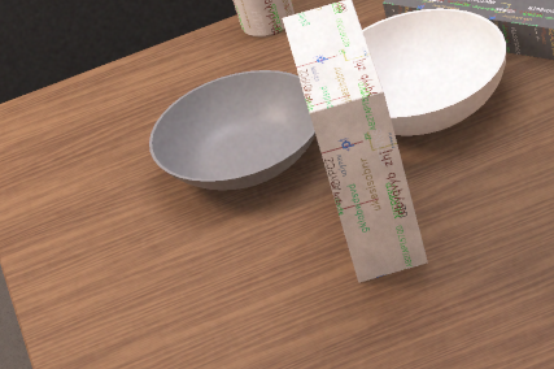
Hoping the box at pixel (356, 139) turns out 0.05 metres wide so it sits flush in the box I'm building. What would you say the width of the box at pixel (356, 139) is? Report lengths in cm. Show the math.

Depth ≈ 166.9 cm
Endpoints: (321, 150), (392, 129)
Span in pixels = sqrt((392 - 321)^2 + (150 - 129)^2) = 74 px
Focal length ≈ 1890 px
Real span = depth * span in pixels / focal length = 166.9 * 74 / 1890 = 6.5 cm
